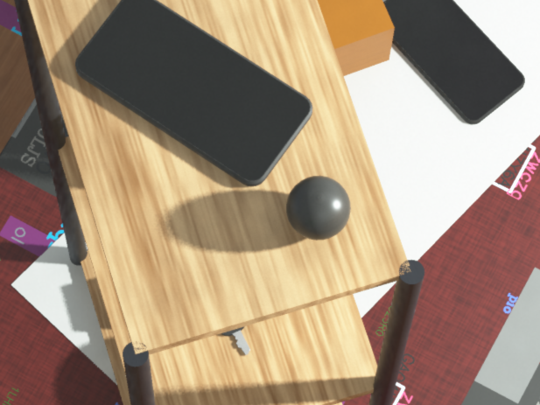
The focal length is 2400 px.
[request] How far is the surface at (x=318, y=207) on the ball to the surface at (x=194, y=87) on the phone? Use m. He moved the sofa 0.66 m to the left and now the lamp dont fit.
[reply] 0.13 m
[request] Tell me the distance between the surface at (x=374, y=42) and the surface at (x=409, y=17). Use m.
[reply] 0.08 m
